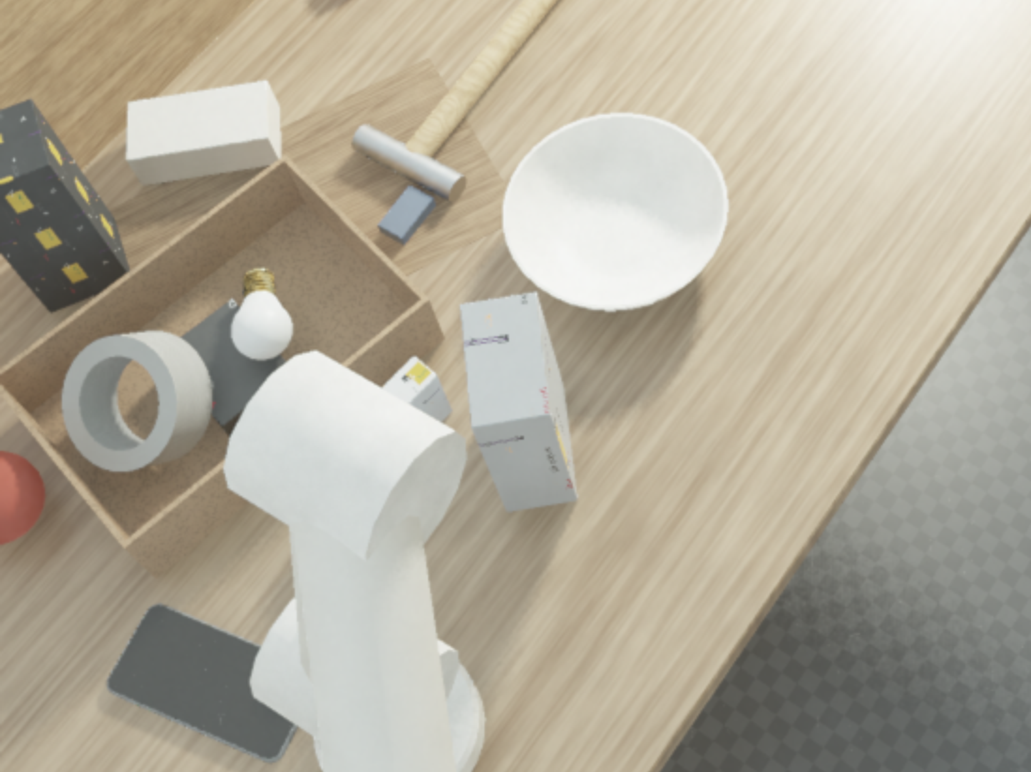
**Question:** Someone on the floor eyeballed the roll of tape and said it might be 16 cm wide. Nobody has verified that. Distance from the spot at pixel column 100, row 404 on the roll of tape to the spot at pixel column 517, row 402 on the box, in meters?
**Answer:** Somewhere around 0.4 m.

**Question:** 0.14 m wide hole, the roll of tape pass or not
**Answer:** yes

